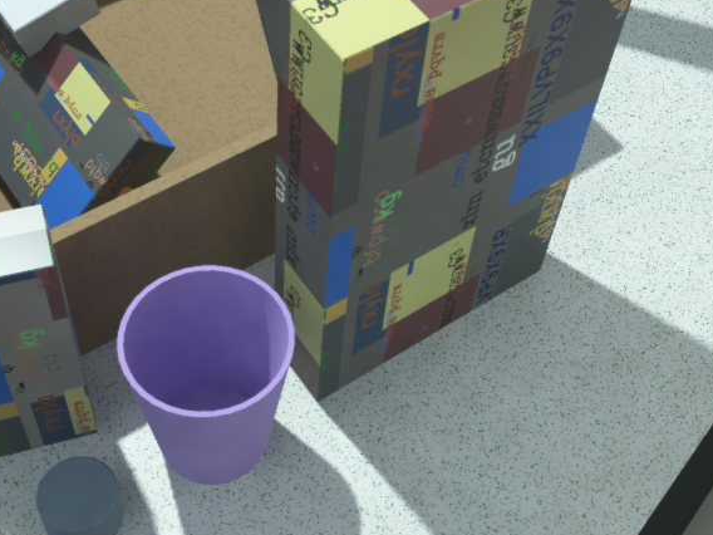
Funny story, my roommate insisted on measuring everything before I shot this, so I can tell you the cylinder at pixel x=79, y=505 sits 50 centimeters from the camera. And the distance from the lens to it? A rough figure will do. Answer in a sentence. The z-distance from the camera to the cylinder at pixel x=79, y=505 is 50 centimeters.
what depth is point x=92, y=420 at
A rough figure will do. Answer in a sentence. The camera depth at point x=92, y=420 is 54 centimeters.
